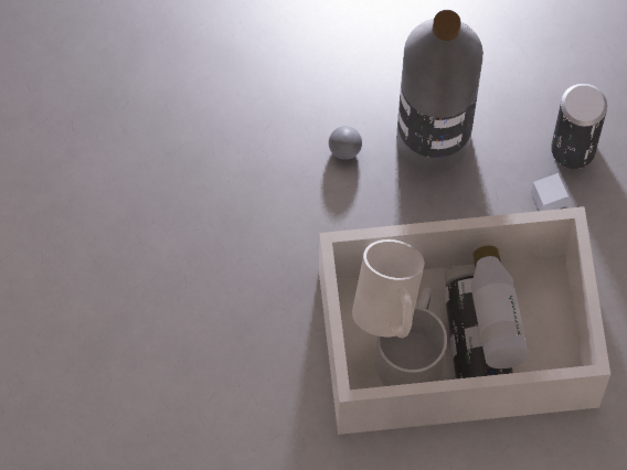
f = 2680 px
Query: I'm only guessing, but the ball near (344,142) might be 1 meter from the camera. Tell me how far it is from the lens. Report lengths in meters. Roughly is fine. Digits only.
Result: 3.1
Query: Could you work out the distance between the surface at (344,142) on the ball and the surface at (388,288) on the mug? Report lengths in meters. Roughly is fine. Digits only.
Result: 0.3
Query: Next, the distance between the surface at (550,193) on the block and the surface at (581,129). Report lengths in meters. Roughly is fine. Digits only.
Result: 0.1
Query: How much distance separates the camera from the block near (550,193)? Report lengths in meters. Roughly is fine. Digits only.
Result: 3.1
